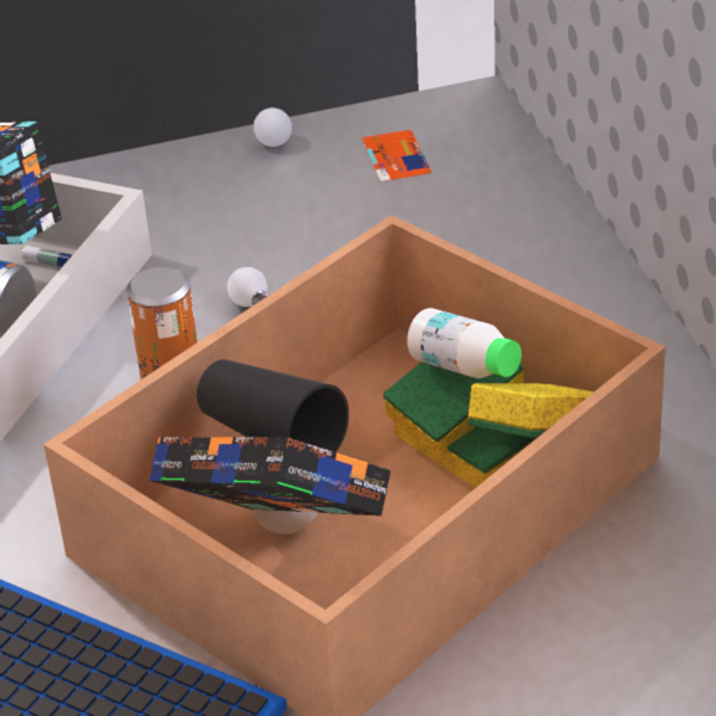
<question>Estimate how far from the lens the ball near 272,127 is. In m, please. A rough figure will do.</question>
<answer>2.1</answer>
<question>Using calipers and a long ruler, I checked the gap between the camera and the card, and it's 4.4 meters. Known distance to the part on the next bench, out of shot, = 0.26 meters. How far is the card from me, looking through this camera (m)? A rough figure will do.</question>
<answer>4.4</answer>
